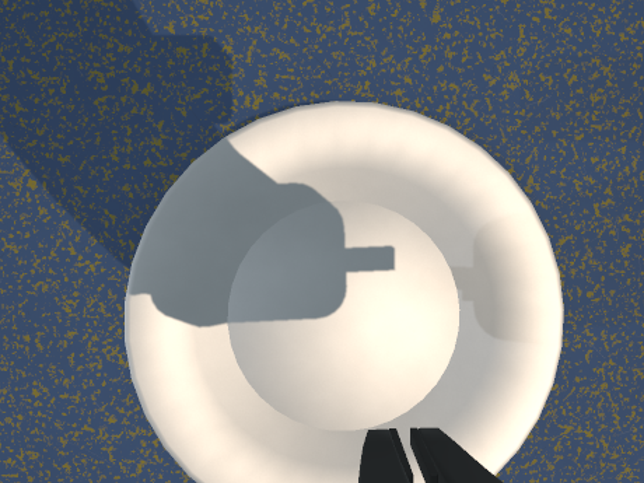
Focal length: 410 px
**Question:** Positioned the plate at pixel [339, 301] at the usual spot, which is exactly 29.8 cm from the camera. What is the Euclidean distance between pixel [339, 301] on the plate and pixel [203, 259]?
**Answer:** 10.2 cm

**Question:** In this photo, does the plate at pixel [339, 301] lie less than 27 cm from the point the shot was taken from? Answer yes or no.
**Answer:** no

